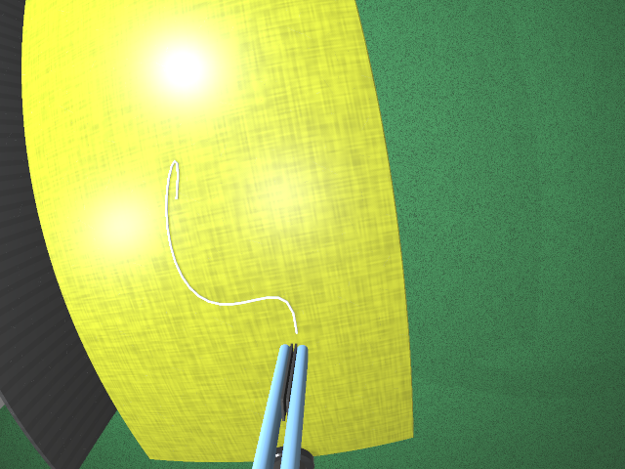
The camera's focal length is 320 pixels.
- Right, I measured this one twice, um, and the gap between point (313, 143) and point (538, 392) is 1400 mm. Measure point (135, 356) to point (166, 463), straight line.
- 1171 mm.
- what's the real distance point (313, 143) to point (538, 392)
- 1400 mm.
